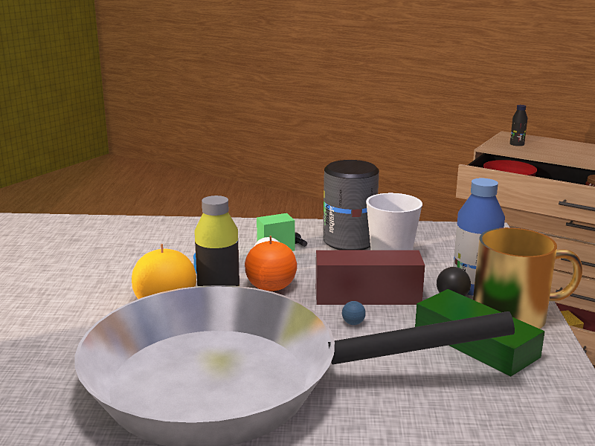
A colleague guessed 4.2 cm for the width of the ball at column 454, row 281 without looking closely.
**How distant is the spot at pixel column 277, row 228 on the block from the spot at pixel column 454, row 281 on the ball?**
around 25.3 cm

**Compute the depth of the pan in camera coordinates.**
around 73.2 cm

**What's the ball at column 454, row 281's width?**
around 3.7 cm

